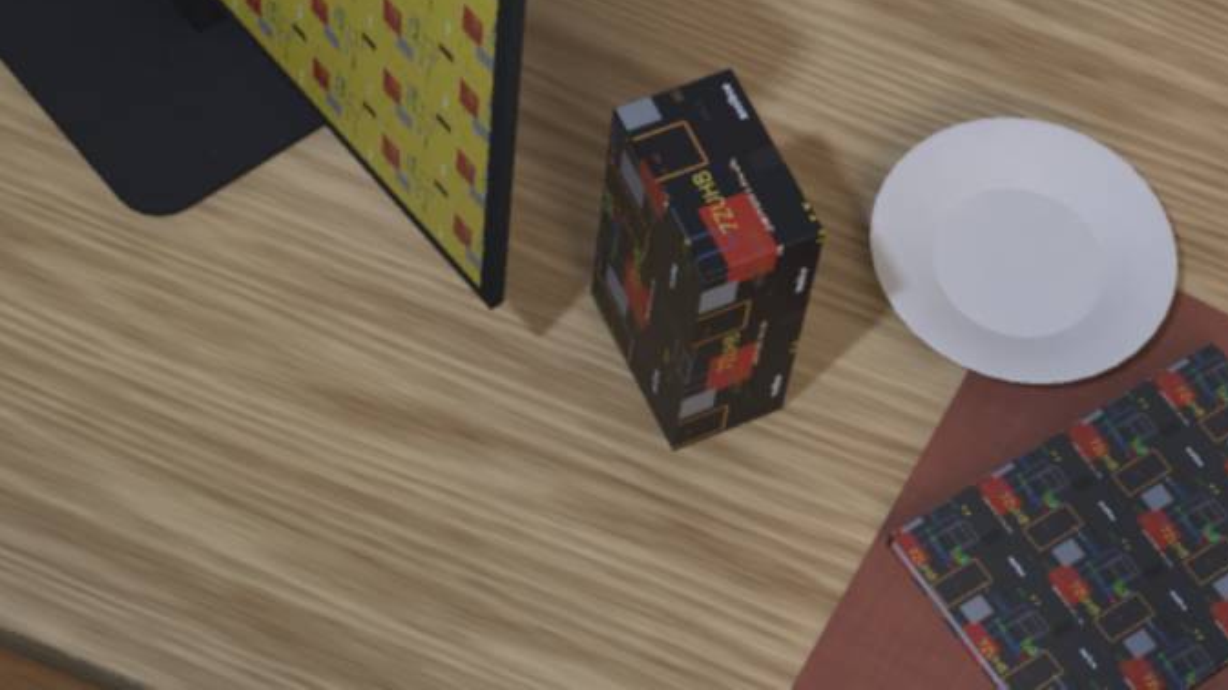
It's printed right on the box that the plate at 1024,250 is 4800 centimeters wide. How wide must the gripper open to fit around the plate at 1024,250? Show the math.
4800 centimeters can't be right, so I'll go by the picture.
Depth ≈ 157.9 cm
Opposite edges: (885, 181), (1160, 319)
Span in pixels = √((1160 - 885)² + (319 - 181)²) = 308 px
Focal length ≈ 2990 px
Actual span = depth · span in pixels / focal length = 157.9 · 308 / 2990 = 16.3 cm
